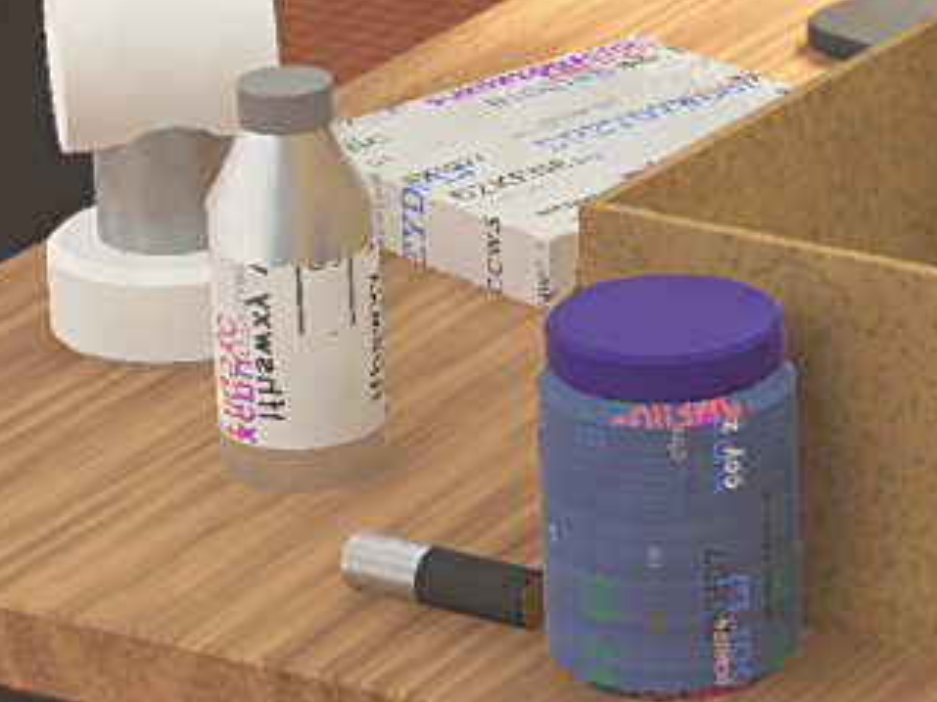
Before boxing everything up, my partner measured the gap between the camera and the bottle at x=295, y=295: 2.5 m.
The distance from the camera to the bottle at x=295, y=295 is 2.5 m.
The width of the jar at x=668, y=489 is 0.1 m.
